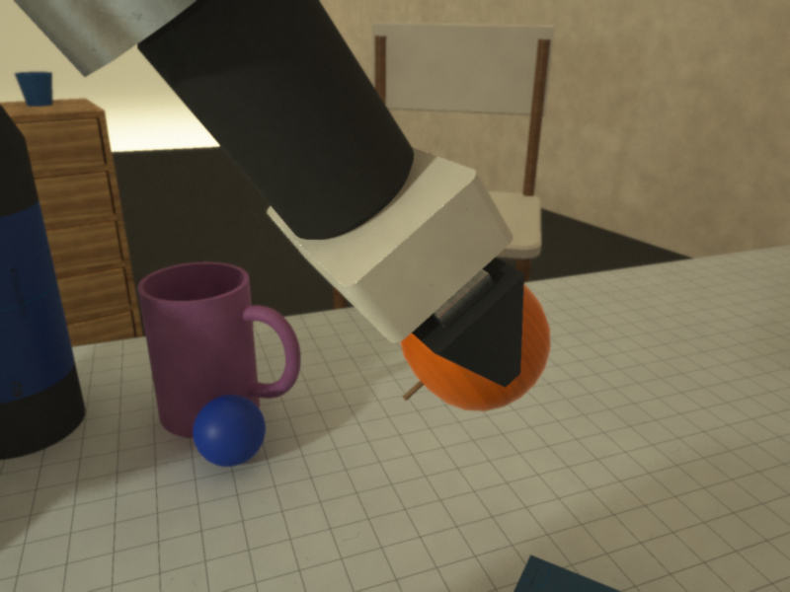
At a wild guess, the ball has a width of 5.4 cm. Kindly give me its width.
about 4.1 cm

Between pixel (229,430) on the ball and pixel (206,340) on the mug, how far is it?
about 5.8 cm

